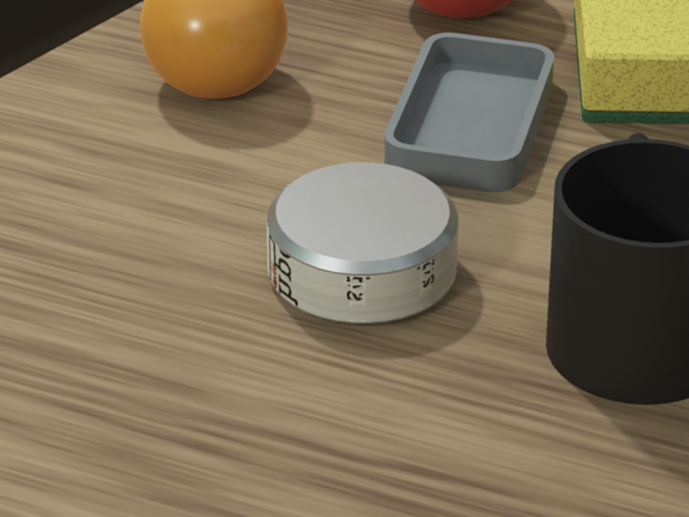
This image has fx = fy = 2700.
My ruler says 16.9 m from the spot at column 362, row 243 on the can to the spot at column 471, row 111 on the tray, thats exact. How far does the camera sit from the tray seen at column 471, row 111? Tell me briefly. Somewhere near 132.3 centimeters.
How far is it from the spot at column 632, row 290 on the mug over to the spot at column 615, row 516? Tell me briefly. About 9.4 centimeters.
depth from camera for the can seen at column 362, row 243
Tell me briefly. Approximately 117.6 centimeters.
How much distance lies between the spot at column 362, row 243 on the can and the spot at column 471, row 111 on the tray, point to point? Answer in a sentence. 16.9 m can't be right. It looks like about 16.9 centimeters.
